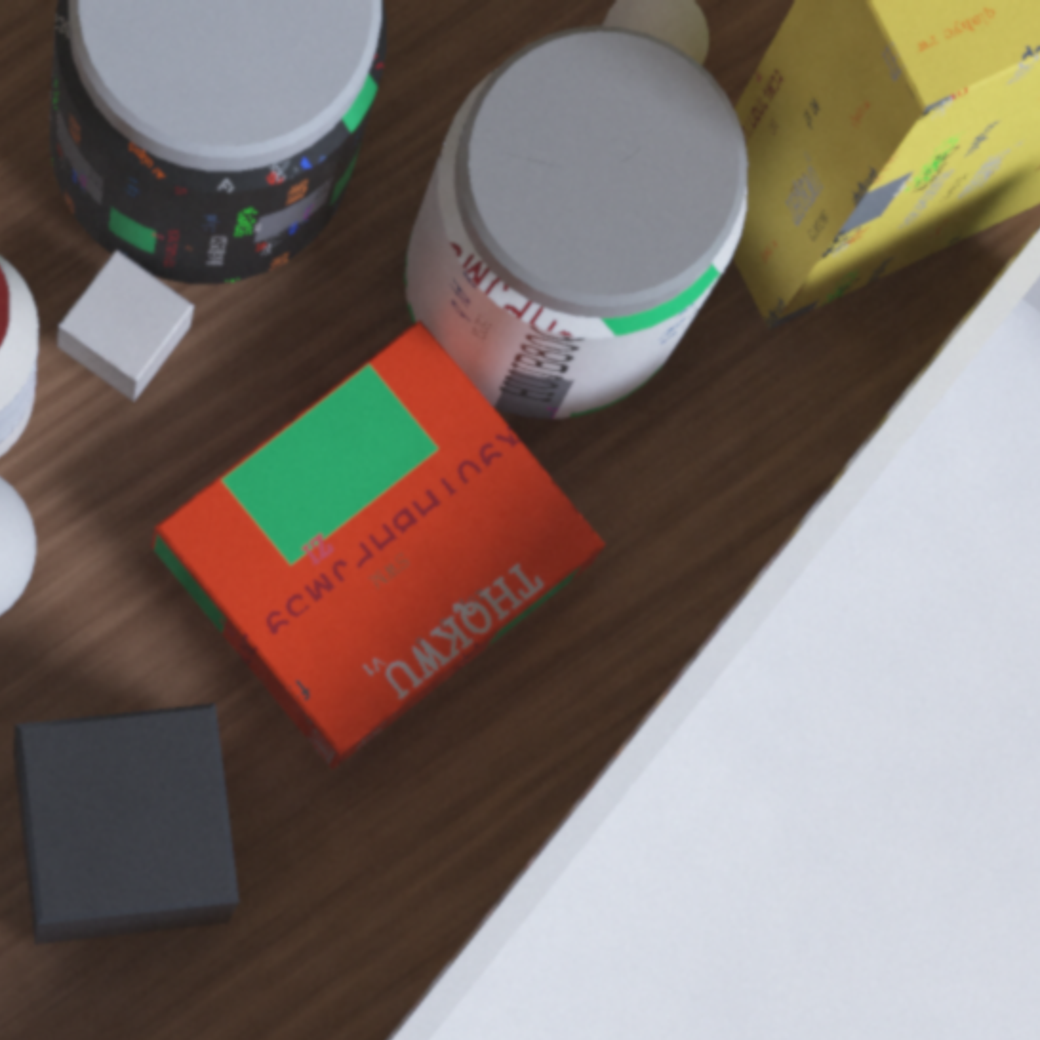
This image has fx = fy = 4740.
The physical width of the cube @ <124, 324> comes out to 25 mm.
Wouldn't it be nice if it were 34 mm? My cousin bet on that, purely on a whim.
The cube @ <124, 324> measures 25 mm across.
